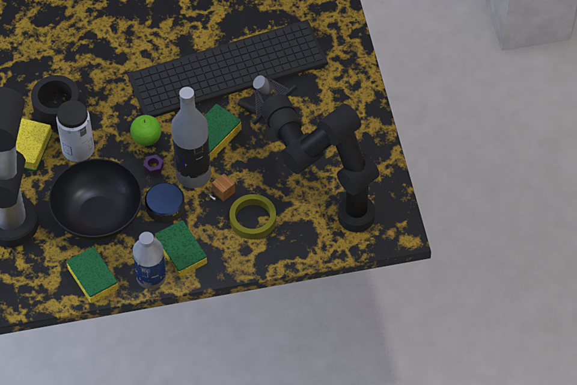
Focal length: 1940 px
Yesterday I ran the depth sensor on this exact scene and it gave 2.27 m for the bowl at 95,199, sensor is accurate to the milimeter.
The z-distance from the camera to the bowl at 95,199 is 2.27 m.
